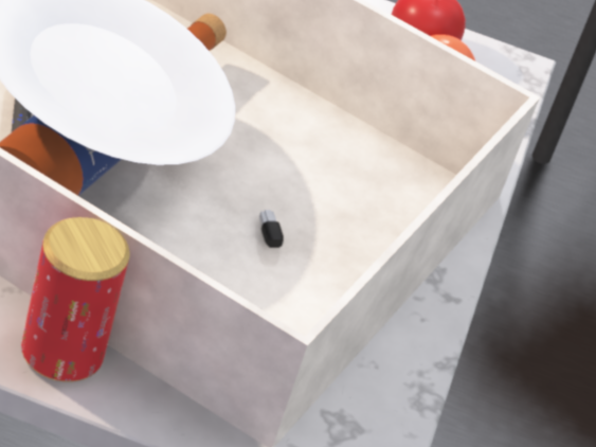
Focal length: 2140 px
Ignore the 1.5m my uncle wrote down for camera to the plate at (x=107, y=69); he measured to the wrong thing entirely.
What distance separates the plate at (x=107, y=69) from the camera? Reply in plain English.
Measured from the camera, the plate at (x=107, y=69) is 1.8m away.

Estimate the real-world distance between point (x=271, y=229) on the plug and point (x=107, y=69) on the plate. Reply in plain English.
From point (x=271, y=229) on the plug to point (x=107, y=69) on the plate it is 0.19m.

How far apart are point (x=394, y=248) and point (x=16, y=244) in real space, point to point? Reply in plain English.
The distance from point (x=394, y=248) to point (x=16, y=244) is 0.3m.

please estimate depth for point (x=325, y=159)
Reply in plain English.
The distance from the camera to point (x=325, y=159) is 1.92m.

